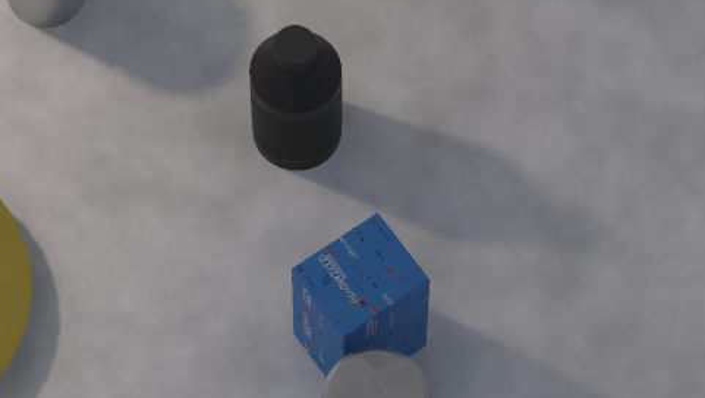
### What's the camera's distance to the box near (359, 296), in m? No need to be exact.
2.5 m

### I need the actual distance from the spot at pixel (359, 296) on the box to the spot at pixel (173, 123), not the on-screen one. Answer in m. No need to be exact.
0.3 m

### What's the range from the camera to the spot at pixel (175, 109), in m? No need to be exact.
2.7 m

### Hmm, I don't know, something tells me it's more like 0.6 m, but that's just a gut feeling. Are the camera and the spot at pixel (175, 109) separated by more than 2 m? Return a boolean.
True

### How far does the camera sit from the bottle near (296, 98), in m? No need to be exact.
2.6 m

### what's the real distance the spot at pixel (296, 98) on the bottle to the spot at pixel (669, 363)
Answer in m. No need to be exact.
0.3 m

